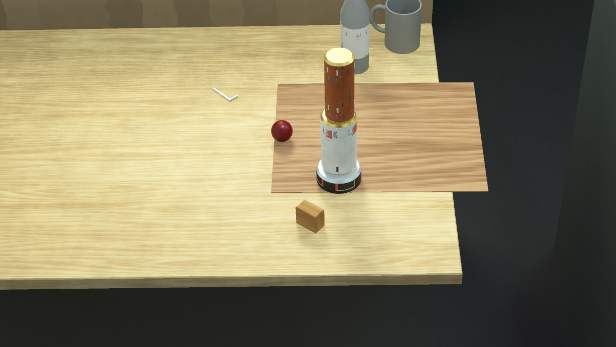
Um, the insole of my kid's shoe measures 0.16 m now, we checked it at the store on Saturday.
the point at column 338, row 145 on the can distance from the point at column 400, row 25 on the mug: 0.45 m
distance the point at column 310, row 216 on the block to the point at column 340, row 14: 0.5 m
